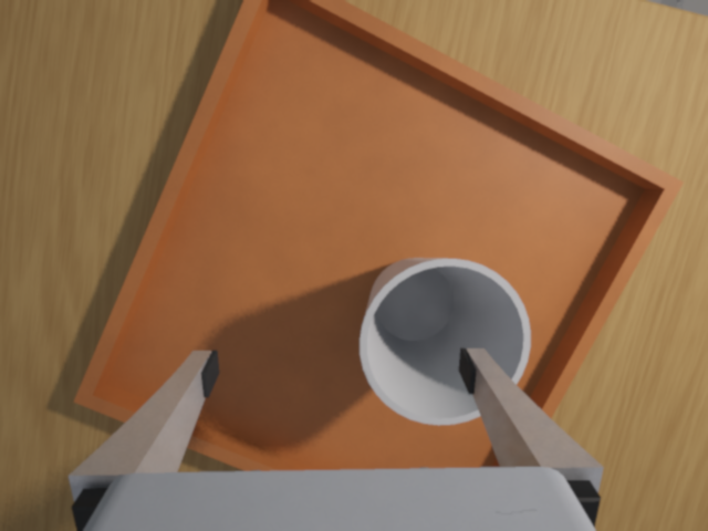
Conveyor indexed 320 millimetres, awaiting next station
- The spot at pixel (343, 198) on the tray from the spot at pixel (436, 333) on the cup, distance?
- About 94 millimetres
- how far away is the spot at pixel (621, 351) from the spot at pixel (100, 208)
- About 314 millimetres
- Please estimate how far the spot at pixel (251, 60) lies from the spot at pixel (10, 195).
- About 149 millimetres
